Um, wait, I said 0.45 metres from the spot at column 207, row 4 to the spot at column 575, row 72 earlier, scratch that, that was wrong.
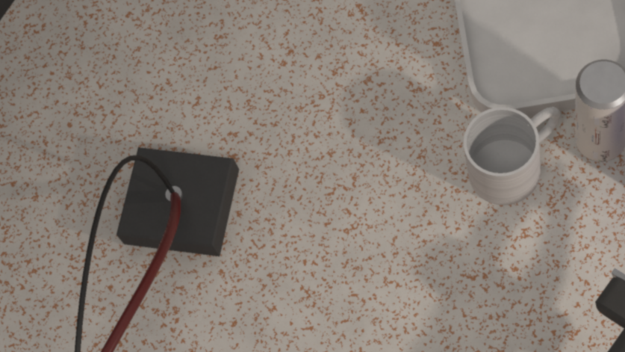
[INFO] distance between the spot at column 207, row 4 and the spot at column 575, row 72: 0.42 metres
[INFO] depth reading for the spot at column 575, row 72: 1.56 metres
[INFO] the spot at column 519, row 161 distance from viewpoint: 1.53 metres
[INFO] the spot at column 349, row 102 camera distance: 1.59 metres
